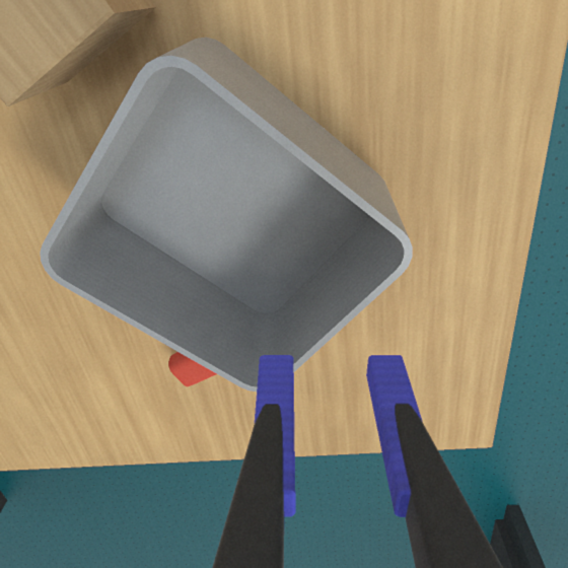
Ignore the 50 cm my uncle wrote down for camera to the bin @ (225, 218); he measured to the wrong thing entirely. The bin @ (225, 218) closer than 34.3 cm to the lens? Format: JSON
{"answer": true}
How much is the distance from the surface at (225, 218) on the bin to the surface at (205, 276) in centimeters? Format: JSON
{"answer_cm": 4.3}
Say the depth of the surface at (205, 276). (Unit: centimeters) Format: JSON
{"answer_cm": 29.5}
